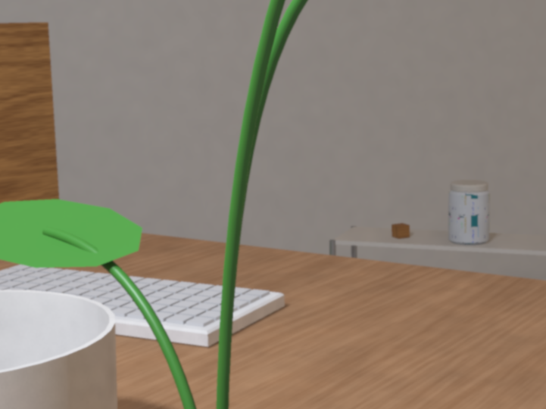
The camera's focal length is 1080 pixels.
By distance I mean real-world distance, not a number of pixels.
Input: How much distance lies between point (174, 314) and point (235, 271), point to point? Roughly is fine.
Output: That's roughly 0.57 metres.
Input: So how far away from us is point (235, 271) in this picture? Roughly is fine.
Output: Looks like 0.33 metres.
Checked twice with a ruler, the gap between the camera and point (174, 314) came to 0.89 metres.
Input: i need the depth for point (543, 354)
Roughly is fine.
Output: Depth: 0.81 metres.
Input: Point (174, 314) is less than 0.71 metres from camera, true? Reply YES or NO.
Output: NO
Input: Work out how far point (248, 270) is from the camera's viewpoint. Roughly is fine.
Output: 1.1 metres from the camera.
